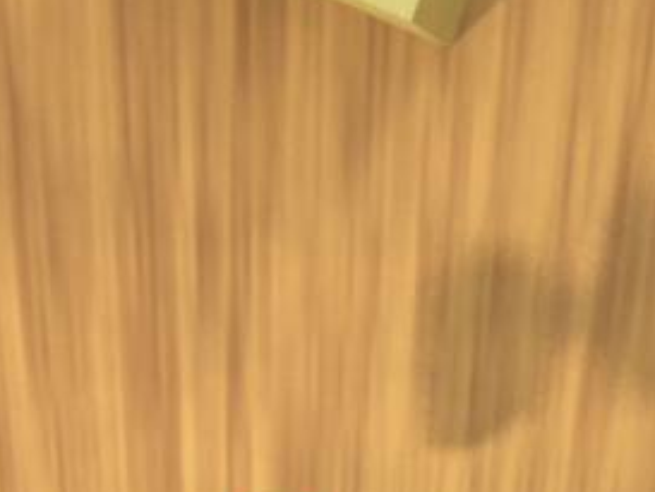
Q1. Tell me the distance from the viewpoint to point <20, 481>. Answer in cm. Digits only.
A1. 20.3

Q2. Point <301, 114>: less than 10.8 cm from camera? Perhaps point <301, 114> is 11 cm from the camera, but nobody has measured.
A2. No

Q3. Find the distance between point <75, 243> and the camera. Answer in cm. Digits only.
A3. 19

